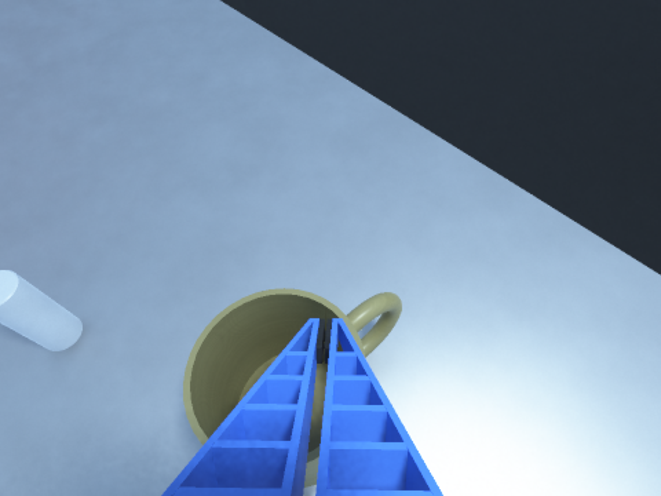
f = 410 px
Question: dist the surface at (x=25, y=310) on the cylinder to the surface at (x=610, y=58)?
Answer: 1774 millimeters.

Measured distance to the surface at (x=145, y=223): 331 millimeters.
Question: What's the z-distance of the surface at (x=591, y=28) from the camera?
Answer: 1516 millimeters.

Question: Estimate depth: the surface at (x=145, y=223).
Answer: 331 millimeters.

